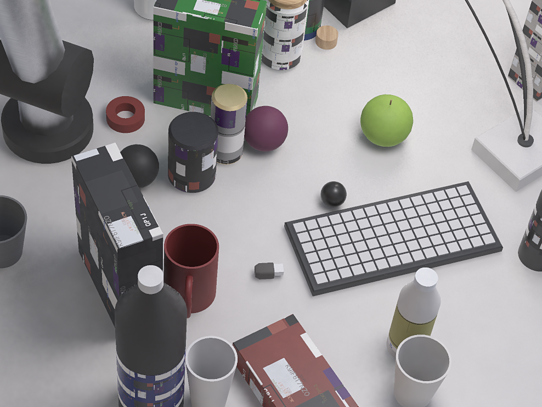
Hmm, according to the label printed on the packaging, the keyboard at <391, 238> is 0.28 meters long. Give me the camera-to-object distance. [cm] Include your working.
True span ≈ 28.0 cm (as stated)
Endpoints: (297, 259), (485, 214)
Span in the image = √((485 - 297)² + (259 - 214)²) = 193 px
Focal length ≈ 1310 px
Distance from the camera = focal length × true span / span in the image = 1310 × 28.0 / 193 = 190.1 cm
